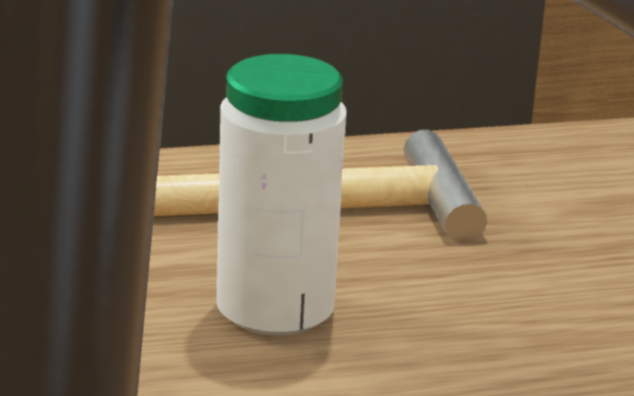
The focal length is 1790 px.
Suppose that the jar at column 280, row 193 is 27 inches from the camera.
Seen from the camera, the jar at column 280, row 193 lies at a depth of 27 inches.
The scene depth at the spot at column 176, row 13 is 62 inches.
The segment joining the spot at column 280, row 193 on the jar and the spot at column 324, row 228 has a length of 1 inch.
